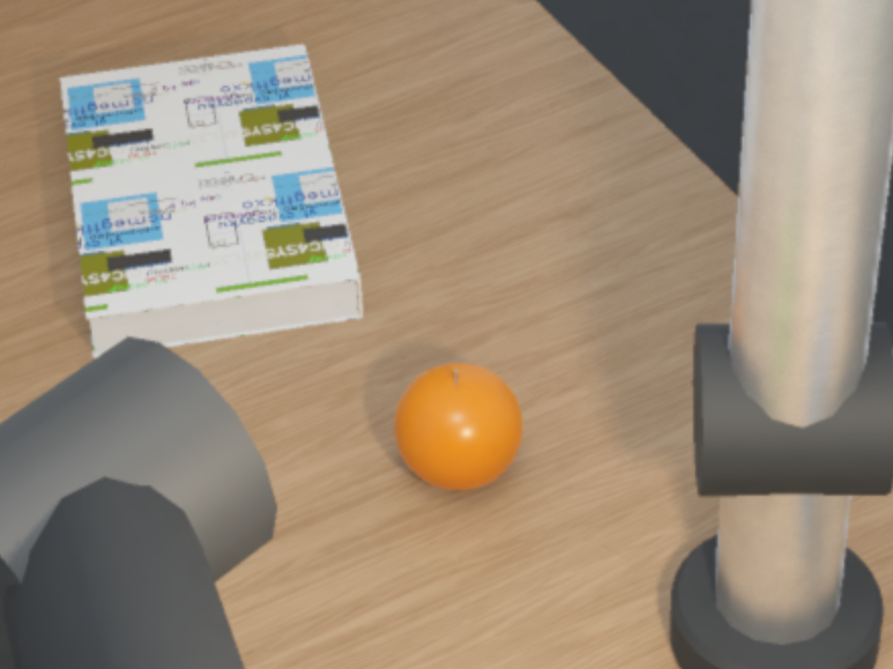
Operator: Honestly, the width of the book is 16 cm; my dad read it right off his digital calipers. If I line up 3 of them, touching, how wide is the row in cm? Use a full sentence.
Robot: It works out to 48 cm.
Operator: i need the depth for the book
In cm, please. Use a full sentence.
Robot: The distance between the lens and the book is 153 cm.
